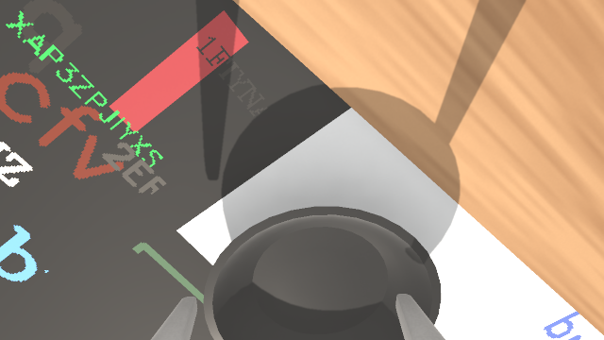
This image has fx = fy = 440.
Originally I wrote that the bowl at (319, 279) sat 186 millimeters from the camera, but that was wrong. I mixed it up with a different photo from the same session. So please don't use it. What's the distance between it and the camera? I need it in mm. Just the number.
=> 158
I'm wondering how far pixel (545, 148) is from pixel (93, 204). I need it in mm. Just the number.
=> 149
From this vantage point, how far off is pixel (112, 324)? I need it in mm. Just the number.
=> 171
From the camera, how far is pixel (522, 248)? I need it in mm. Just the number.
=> 159
